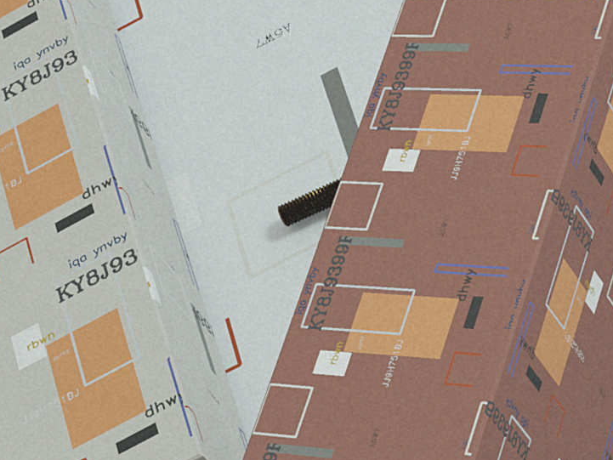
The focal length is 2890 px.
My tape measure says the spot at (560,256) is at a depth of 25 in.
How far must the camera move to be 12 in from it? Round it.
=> It works out to 13 in.
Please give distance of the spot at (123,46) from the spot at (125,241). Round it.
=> Straight line: 6 in.
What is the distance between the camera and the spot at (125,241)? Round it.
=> It's 36 in away.
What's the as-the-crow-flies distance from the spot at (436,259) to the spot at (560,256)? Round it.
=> It comes to 1 in.
